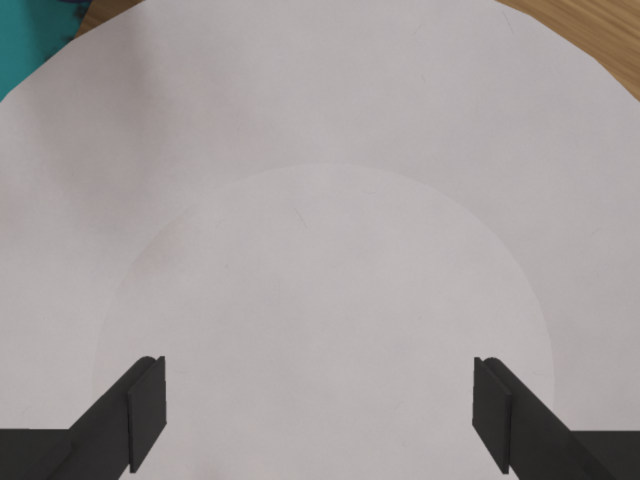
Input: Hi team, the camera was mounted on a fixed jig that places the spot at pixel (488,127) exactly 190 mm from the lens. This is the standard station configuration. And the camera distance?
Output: 190 mm
